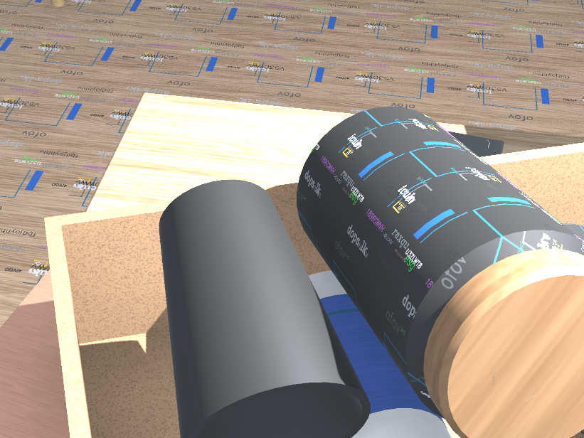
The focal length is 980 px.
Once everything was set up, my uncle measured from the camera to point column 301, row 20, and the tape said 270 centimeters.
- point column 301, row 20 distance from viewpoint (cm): 270
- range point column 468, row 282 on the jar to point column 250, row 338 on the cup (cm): 9
